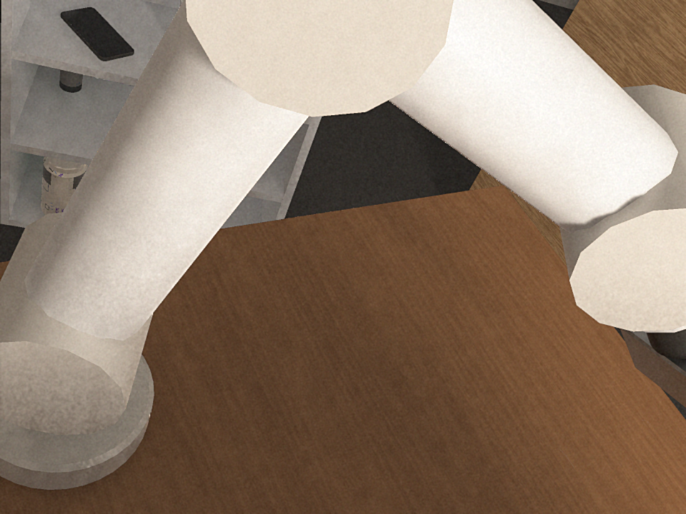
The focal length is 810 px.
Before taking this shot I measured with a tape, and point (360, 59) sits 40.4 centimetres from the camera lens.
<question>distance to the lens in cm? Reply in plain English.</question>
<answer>40.4 centimetres.</answer>
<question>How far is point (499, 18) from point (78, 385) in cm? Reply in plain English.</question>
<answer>41.6 centimetres</answer>
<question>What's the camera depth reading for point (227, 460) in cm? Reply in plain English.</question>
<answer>80.6 centimetres.</answer>
